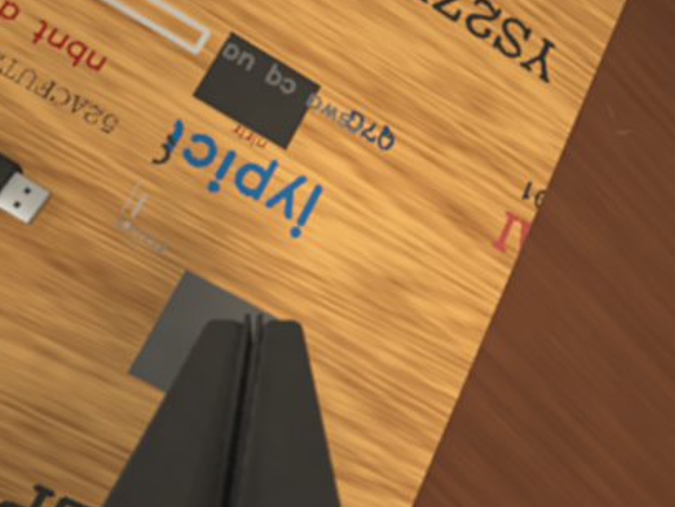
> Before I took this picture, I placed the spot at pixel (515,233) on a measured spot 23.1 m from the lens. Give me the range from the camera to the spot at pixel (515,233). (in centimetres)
Roughly 23.1 centimetres. The 23.1 m figure must have the wrong number or unit.
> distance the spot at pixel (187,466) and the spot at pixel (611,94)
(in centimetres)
25.4 centimetres
